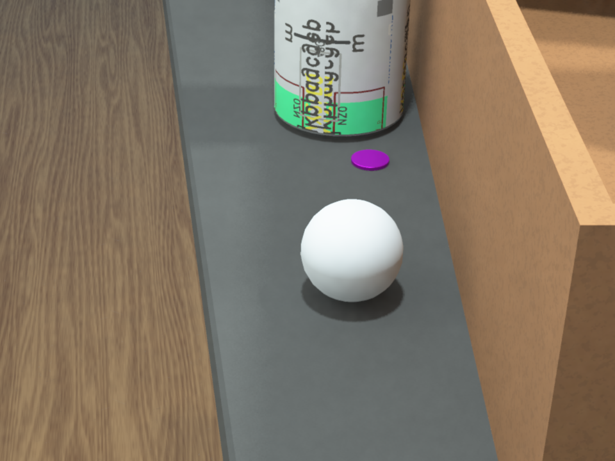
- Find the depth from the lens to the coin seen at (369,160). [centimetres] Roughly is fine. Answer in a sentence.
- The distance between the lens and the coin seen at (369,160) is 56 centimeters.
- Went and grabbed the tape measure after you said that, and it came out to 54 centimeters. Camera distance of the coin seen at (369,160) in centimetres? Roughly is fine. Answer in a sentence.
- The camera depth at the coin seen at (369,160) is 54 centimeters.
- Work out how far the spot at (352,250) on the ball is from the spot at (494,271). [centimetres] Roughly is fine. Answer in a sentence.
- Measured in 3D, the distance from the spot at (352,250) on the ball to the spot at (494,271) is 6 centimeters.
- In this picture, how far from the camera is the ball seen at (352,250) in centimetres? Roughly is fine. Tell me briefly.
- The ball seen at (352,250) sits 42 centimeters from the camera.
